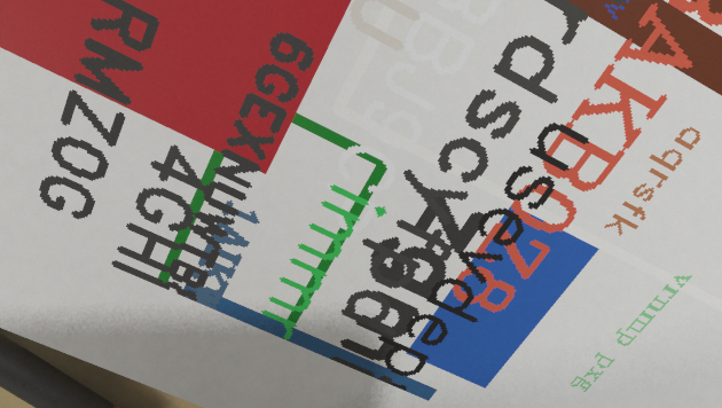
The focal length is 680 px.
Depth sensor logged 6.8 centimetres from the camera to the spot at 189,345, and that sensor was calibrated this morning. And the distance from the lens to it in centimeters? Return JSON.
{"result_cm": 6.8}
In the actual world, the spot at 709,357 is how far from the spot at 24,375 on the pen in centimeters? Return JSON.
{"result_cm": 14.9}
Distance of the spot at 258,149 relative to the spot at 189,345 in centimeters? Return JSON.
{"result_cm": 2.3}
